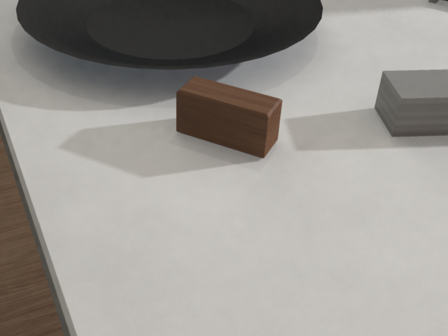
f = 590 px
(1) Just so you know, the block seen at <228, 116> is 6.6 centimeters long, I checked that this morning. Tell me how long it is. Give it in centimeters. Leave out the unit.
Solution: 6.6
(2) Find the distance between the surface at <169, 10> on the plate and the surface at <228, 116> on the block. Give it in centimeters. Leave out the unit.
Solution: 21.3
